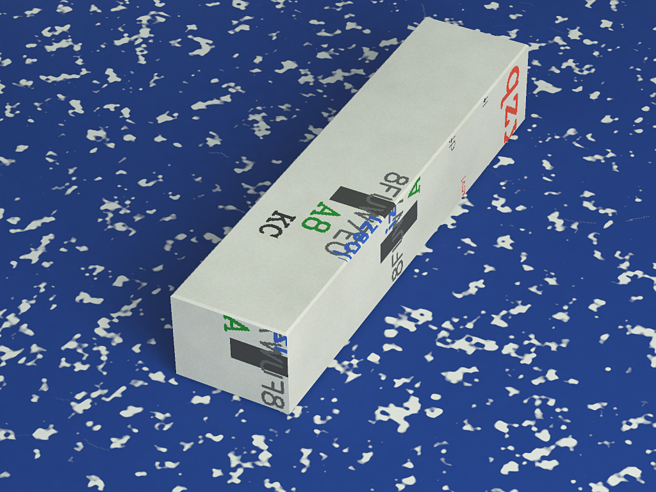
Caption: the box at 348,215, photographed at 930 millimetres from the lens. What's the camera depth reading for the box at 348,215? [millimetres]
930 millimetres
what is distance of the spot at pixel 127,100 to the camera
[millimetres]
about 1078 millimetres
